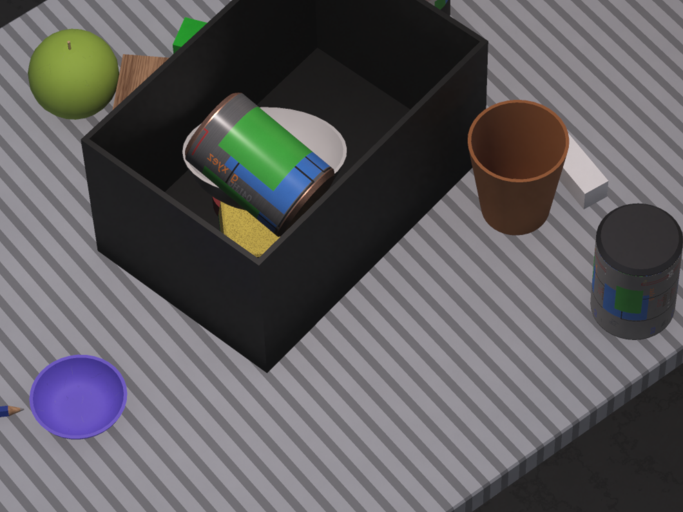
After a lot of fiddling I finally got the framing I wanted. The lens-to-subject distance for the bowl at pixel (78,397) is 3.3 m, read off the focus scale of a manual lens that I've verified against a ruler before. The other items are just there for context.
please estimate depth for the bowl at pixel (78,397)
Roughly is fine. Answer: 3.3 m
